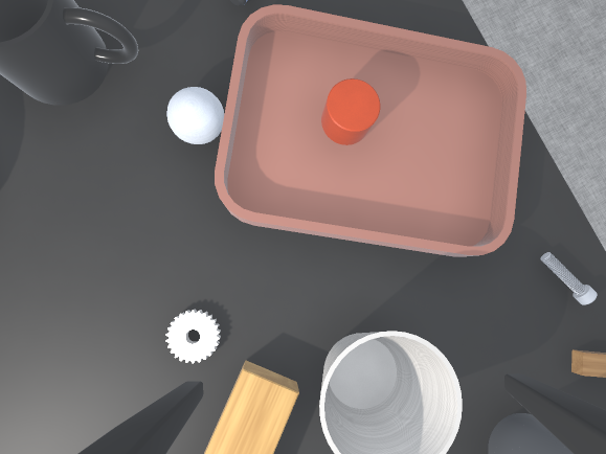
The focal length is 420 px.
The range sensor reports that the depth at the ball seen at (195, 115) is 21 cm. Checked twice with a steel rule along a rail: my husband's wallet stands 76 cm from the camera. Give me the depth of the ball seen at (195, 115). 21 cm
